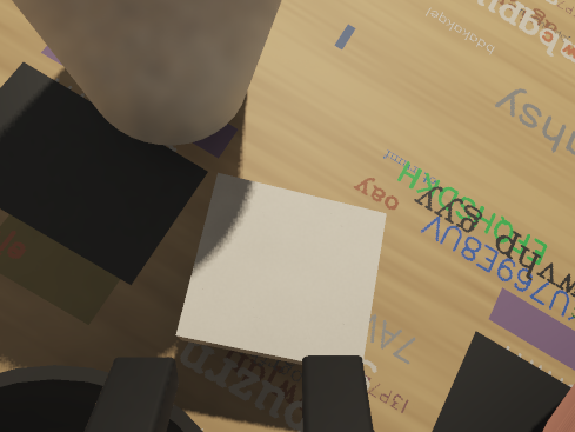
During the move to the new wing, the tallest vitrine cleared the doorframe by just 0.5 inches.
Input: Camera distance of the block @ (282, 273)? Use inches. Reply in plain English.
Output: In camera coordinates, the block @ (282, 273) has a depth of 5.2 inches.
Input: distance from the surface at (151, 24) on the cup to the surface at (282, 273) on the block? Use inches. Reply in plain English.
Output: Taking depth into account, the surface at (151, 24) on the cup and the surface at (282, 273) on the block are 2.5 inches apart.
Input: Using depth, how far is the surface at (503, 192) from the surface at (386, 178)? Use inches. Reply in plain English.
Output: The direct distance between the surface at (503, 192) and the surface at (386, 178) works out to 1.6 inches.
